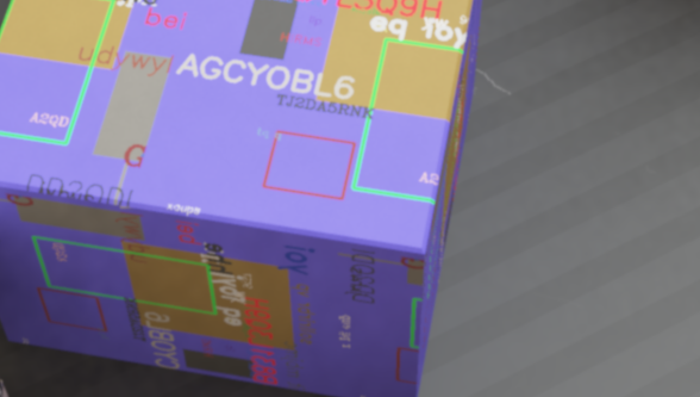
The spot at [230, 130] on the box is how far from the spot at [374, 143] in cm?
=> About 3 cm
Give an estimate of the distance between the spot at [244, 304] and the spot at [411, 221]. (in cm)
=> About 4.9 cm
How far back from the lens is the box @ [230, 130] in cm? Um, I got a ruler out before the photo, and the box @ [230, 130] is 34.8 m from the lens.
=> That 34.8 m doesn't fit this picture. I'd estimate 34.8 cm.
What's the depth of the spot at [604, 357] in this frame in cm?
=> About 40.3 cm
